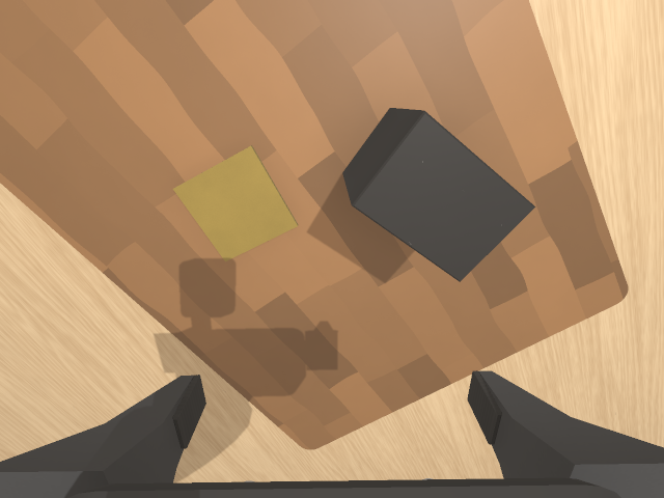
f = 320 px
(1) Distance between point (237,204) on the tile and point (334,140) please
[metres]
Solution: Approx. 0.09 m
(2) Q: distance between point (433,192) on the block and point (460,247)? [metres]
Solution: Approx. 0.037 m
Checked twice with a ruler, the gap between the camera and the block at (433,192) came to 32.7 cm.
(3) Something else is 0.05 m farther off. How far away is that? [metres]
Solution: 0.377 m
